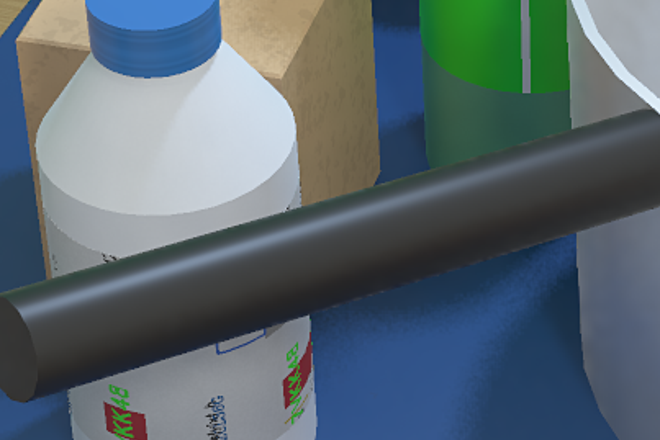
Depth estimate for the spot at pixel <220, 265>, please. approx. 0.709 m
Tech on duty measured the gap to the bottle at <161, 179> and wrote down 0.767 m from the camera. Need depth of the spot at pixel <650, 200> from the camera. approx. 0.745 m
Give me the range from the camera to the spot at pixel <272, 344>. approx. 0.803 m
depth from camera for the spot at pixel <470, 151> approx. 0.898 m
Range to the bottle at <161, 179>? 0.767 m
